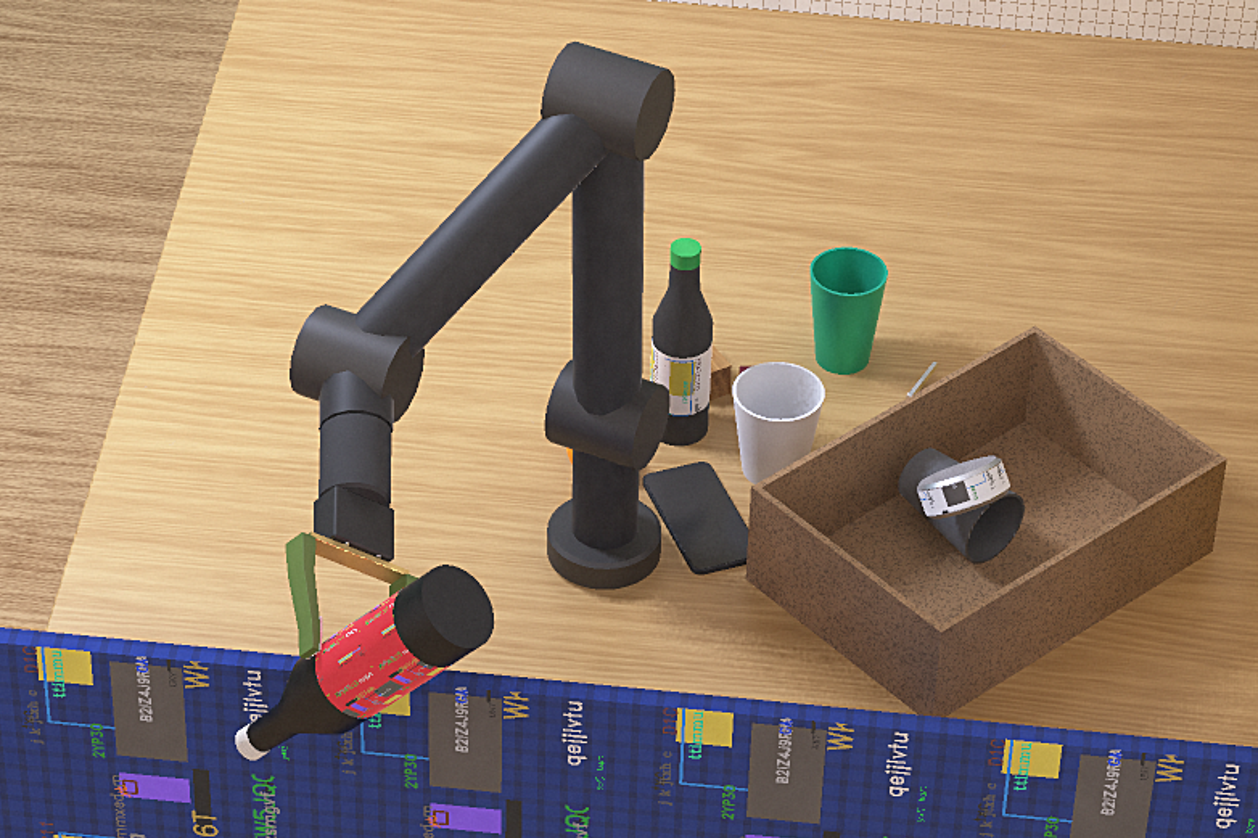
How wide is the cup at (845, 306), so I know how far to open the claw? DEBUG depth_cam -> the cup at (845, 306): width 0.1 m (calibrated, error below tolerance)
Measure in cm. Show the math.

Real size = 10.0 cm (your figure)
So the width is 10.0 cm.
